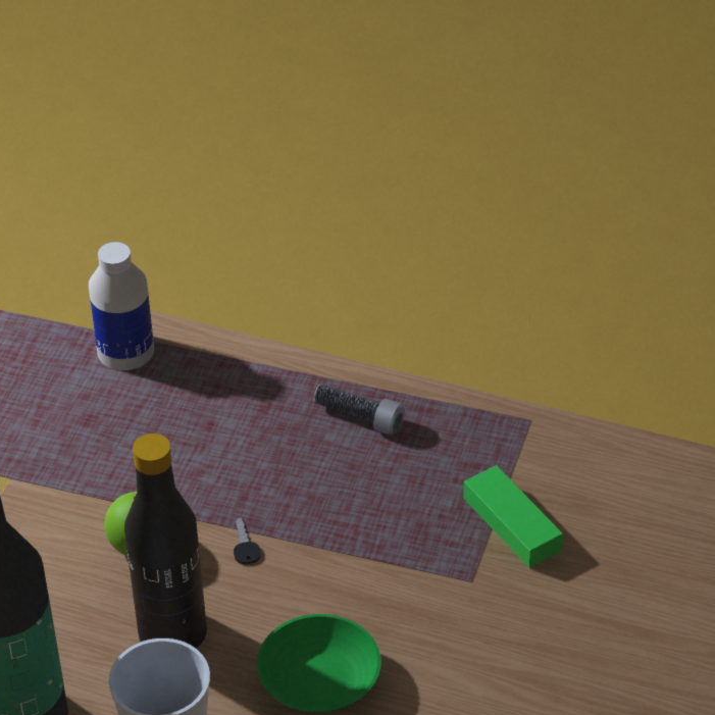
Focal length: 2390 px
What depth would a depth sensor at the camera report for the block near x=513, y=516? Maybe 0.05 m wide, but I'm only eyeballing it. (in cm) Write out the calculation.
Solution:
Actual size ~ 4.3 cm
Edges: (495, 532), (529, 500)
Apparent size = sqrt((529 - 495)**2 + (532 - 500)**2) = 47 px
Depth = focal length * actual size / apparent size = 2390 * 4.3 / 47 = 218.7 cm
